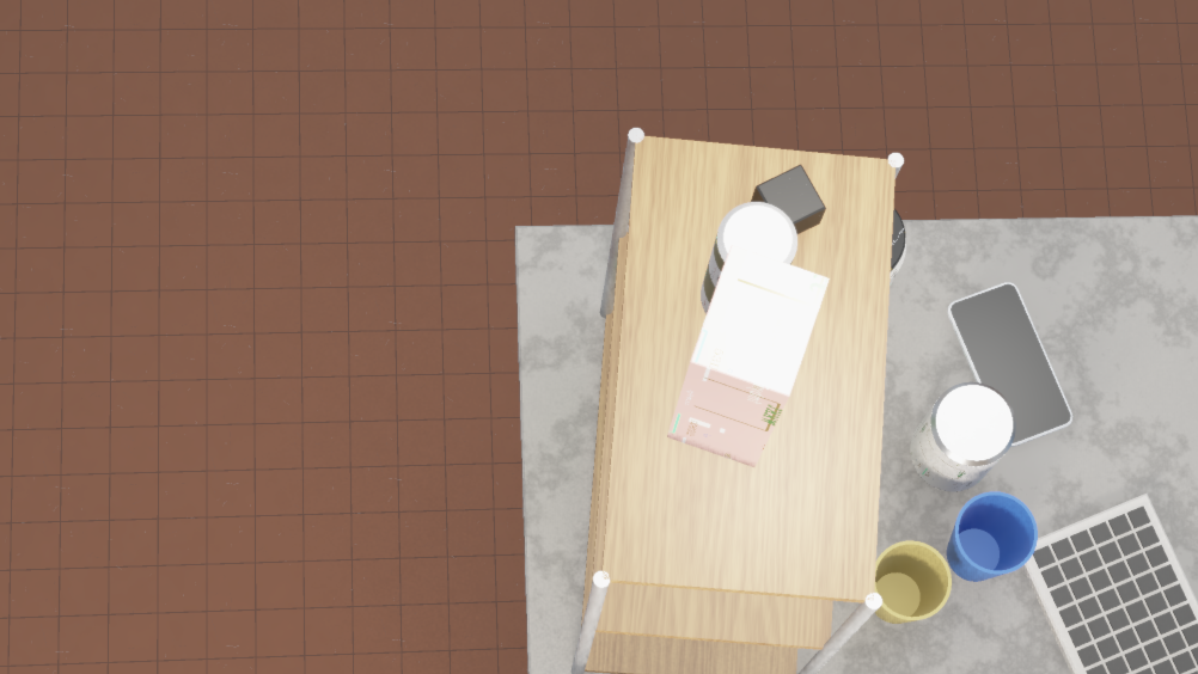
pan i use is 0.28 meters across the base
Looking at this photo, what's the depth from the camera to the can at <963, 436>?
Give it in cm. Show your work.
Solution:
Physical span: about 7.1 cm
Opposite edges: (931, 409), (994, 464)
Span in pixels = sqrt((994 - 931)^2 + (464 - 409)^2) = 84 px
Focal length: about 2420 px
Depth = focal length * physical span / span in pixels = 2420 * 7.1 / 84 = 204.5 cm
